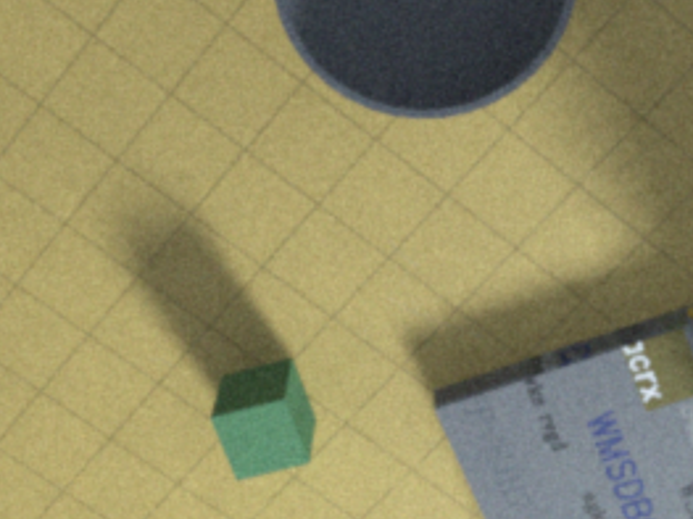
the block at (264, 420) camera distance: 0.444 metres
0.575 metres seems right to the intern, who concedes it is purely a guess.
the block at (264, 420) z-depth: 0.444 metres
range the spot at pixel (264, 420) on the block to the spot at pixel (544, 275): 0.11 metres
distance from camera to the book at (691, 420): 0.453 metres
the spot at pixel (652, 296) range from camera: 0.444 metres
